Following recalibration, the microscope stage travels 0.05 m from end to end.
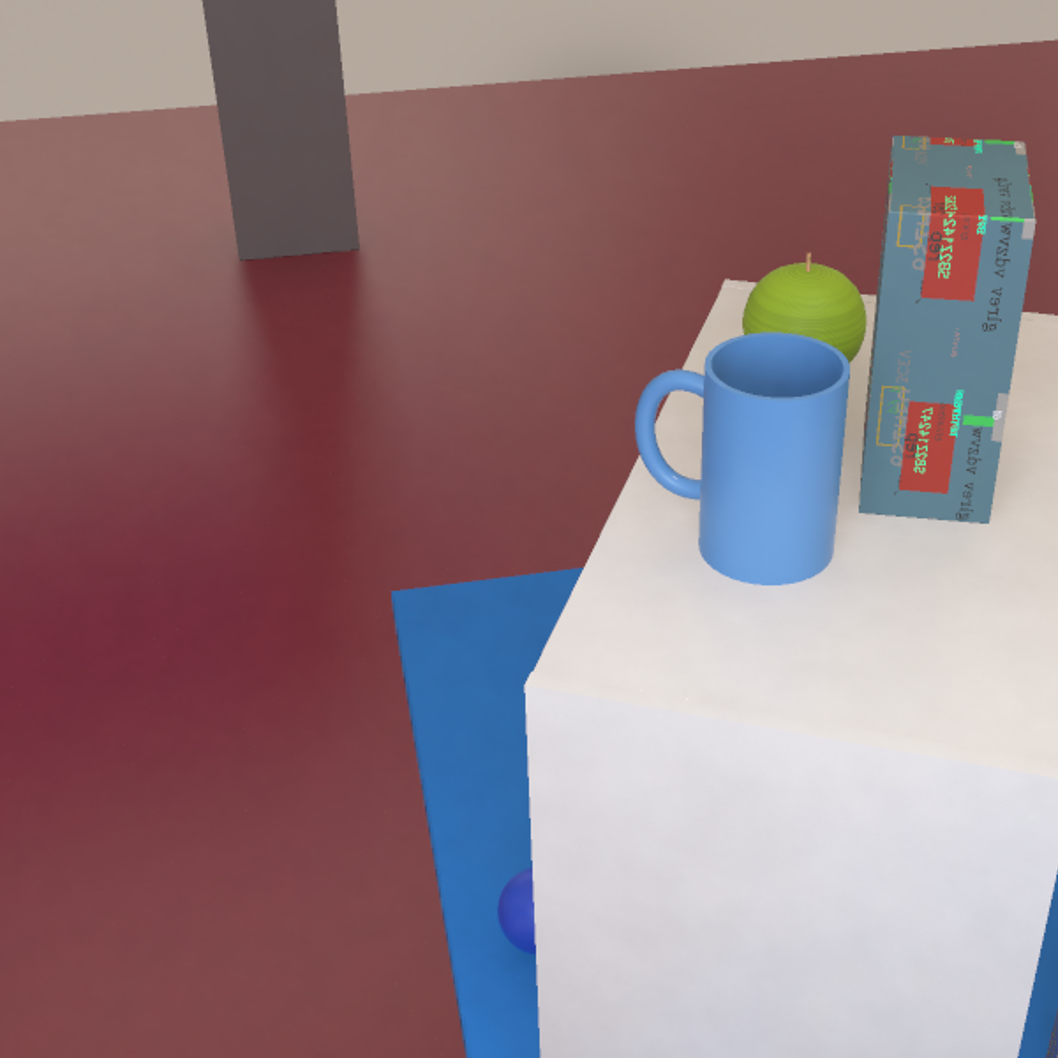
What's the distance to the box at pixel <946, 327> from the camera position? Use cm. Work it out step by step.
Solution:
Physical size ≈ 6.5 cm
Edge pixels: (876, 321), (1018, 334)
Apparent size = √((1018 − 876)² + (334 − 321)²) = 143 px
Focal length ≈ 1610 px
Distance = focal length × physical size / apparent size = 1610 × 6.5 / 143 = 73.2 cm
